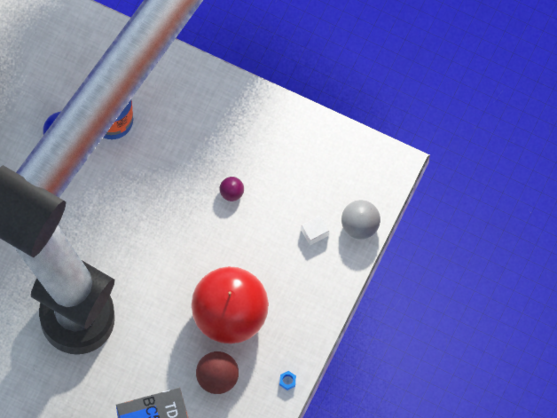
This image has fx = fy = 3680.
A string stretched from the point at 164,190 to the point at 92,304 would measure 0.7 feet.
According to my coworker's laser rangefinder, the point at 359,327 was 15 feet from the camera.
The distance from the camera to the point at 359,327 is 15 feet.
